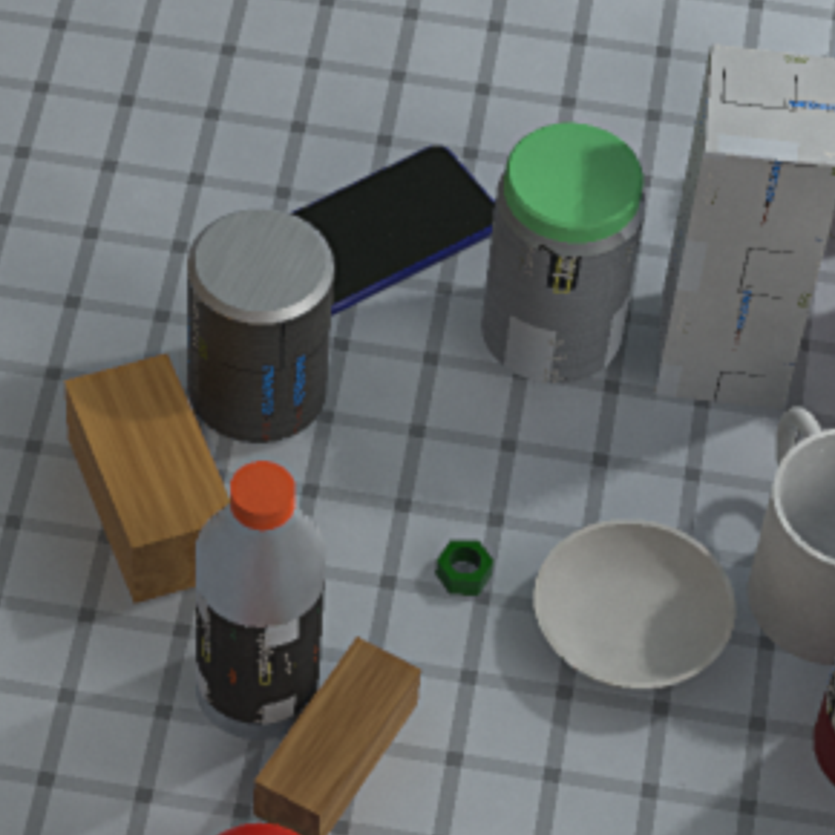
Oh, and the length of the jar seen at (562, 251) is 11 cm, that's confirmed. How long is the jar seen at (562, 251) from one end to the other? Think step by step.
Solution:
Physical size = 11.0 cm (as stated)
So the length is 11.0 cm.
